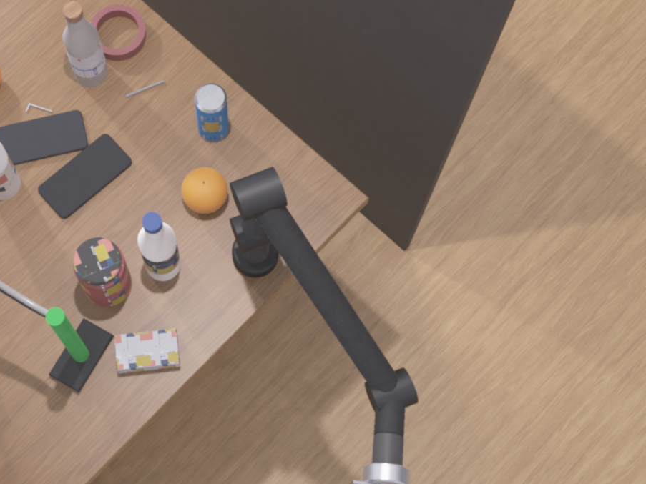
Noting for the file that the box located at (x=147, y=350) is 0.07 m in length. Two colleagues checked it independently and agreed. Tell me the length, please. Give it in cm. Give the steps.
True size ≈ 7.0 cm (your figure)
No estimate is needed, so the answer is 7.0 cm.
